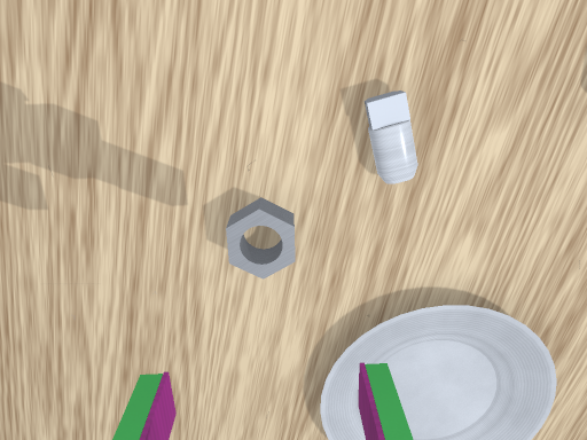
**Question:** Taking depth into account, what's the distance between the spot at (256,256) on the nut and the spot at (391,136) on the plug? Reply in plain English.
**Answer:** The 3D distance between the spot at (256,256) on the nut and the spot at (391,136) on the plug comes to 10.4 cm.

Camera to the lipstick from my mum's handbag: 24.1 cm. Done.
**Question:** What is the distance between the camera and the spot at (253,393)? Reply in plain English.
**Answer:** The range from the camera to the spot at (253,393) is 30.7 cm.

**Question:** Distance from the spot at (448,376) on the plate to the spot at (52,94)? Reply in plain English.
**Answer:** The 3D distance between the spot at (448,376) on the plate and the spot at (52,94) comes to 30.9 cm.

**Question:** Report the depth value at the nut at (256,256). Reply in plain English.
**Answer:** In camera coordinates, the nut at (256,256) has a depth of 25.2 cm.

